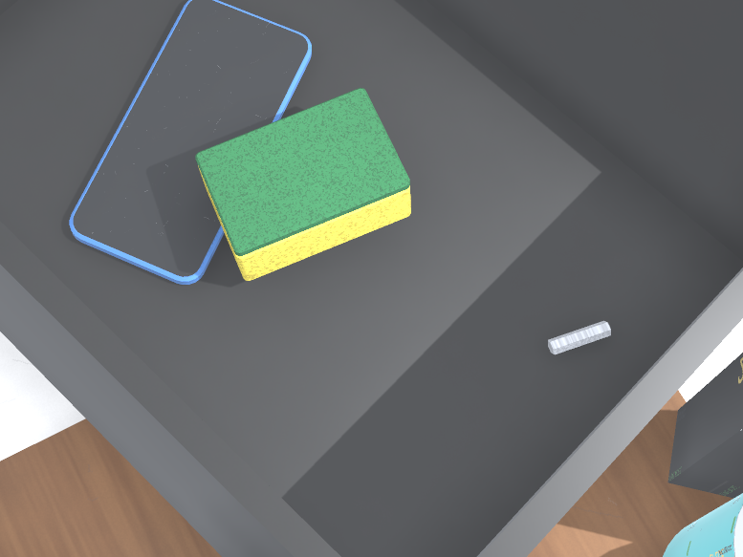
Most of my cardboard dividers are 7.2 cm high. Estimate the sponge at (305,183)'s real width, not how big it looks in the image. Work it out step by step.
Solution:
Distance ≈ 66.0 cm
Endpoints: (219, 218), (393, 147)
Size in pixels = √((393 − 219)² + (218 − 147)²) = 188 px
Focal length ≈ 1380 px
Physical size = distance × size in pixels ÷ focal length = 66.0 × 188 ÷ 1380 = 9.0 cm
